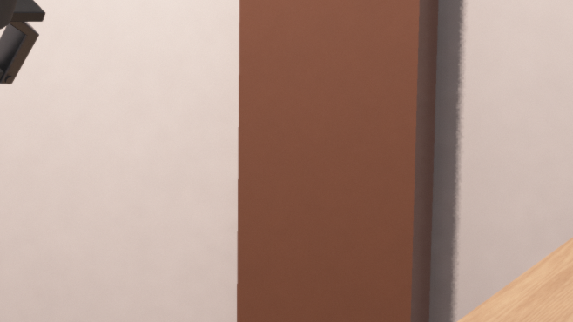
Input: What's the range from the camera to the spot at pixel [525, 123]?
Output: Roughly 329.3 centimetres.
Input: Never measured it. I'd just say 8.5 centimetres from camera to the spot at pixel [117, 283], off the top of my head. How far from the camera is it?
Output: 359.6 centimetres or so.
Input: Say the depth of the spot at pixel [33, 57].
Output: Roughly 357.1 centimetres from the viewpoint.
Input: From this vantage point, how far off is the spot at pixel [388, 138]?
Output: It's 326.8 centimetres away.
